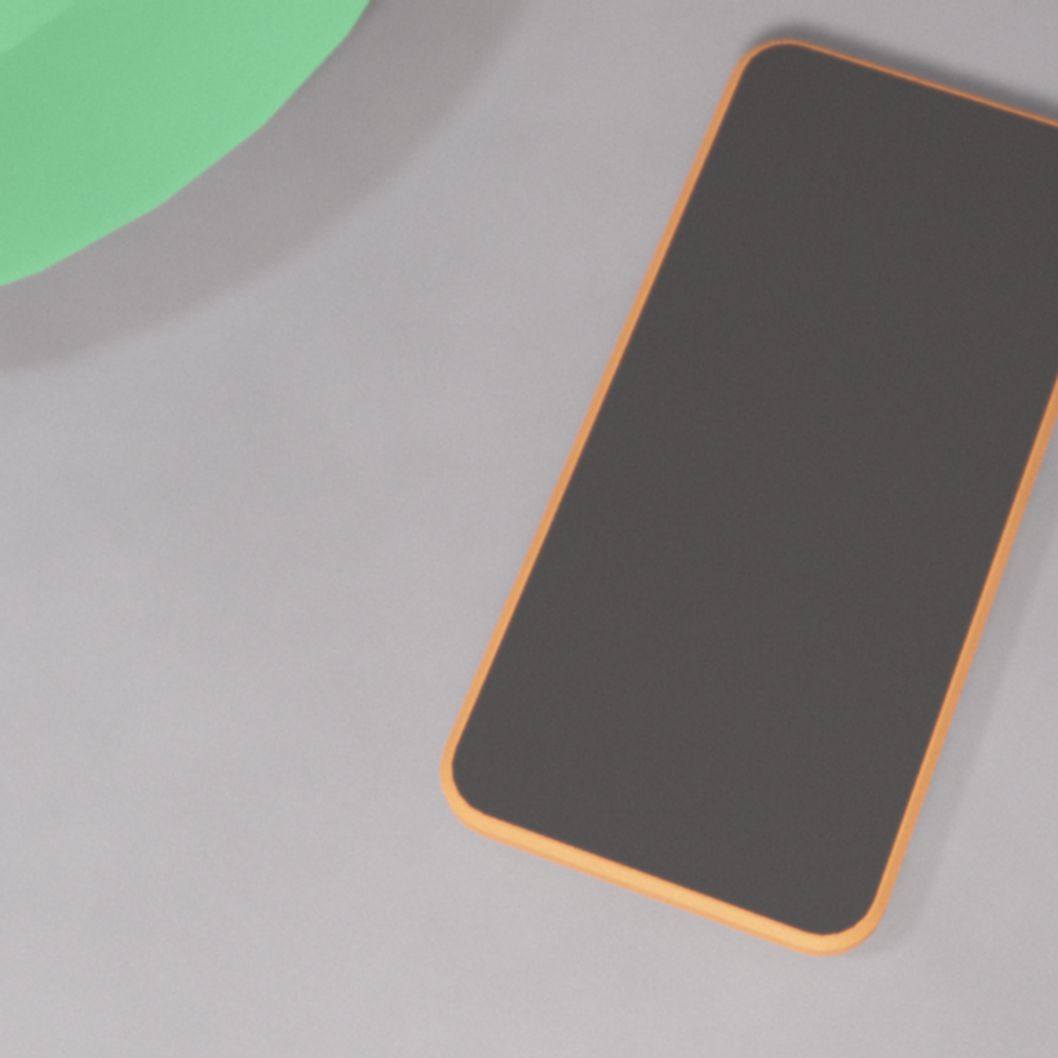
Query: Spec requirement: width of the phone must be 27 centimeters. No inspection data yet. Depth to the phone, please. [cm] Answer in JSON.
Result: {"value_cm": 40.4}
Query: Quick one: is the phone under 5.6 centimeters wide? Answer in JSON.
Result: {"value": false}
